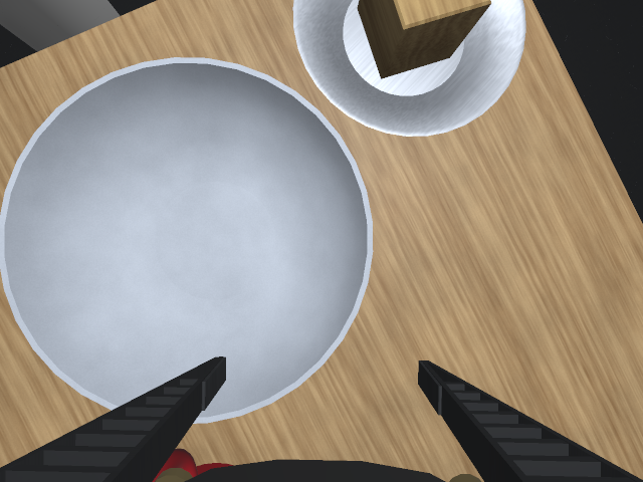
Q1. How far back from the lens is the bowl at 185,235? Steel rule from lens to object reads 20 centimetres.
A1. It's 20 centimetres, as stated.

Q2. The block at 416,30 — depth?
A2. That's 16.6 centimetres.

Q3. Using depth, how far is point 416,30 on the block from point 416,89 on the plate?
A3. Straight line: 4.8 centimetres.

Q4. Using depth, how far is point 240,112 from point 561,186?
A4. It comes to 22 centimetres.

